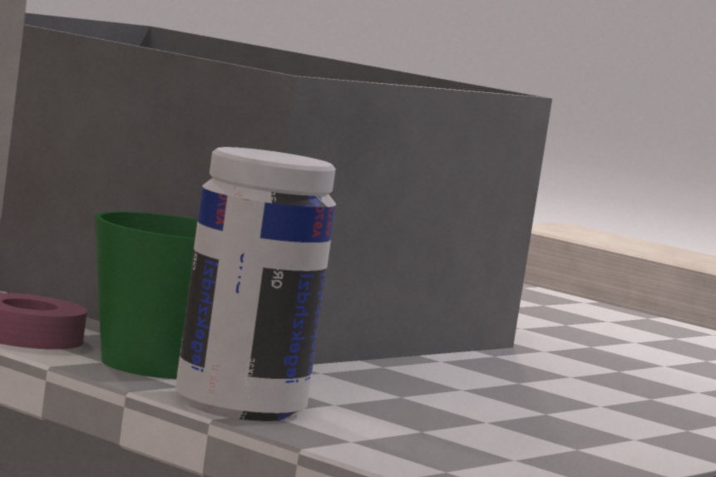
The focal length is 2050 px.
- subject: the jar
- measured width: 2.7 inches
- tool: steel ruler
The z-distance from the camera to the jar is 40.8 inches.
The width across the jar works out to 2.7 inches.
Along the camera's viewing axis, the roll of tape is 45.4 inches out.
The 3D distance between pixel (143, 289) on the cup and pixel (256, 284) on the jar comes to 3.9 inches.
